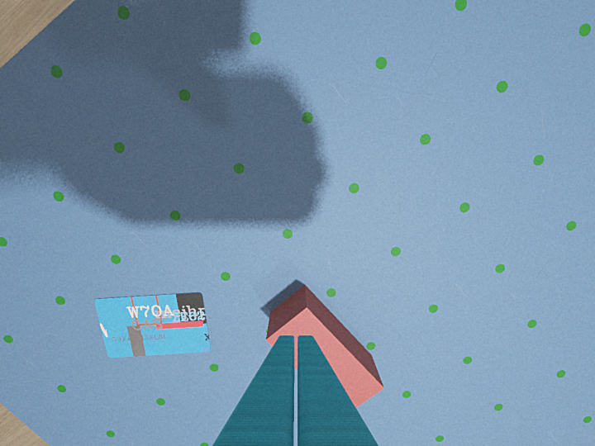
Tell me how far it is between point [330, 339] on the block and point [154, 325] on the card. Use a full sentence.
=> Taking depth into account, point [330, 339] on the block and point [154, 325] on the card are 14.4 cm apart.
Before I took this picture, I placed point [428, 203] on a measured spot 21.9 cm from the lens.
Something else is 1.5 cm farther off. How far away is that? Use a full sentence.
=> It works out to 23.4 cm.
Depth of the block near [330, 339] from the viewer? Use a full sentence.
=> The camera sees the block near [330, 339] at a depth of 20.4 cm.
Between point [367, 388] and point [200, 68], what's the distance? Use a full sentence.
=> The 3D distance between point [367, 388] and point [200, 68] comes to 25.2 cm.
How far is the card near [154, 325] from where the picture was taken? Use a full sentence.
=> The depth of the card near [154, 325] is 24 cm.
